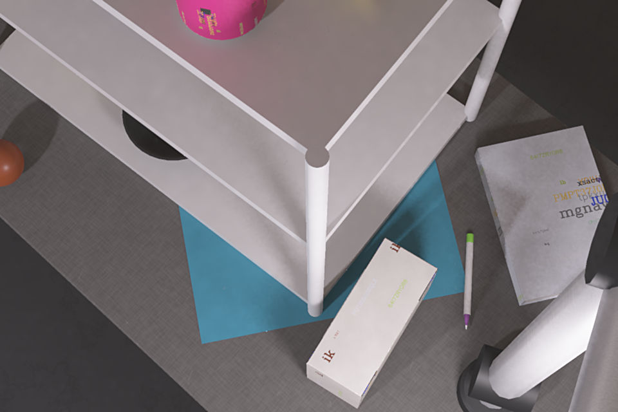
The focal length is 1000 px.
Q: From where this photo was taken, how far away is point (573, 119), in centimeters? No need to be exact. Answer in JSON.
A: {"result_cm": 197}
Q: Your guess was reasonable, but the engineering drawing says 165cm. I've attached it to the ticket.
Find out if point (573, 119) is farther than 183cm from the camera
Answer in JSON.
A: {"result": false}
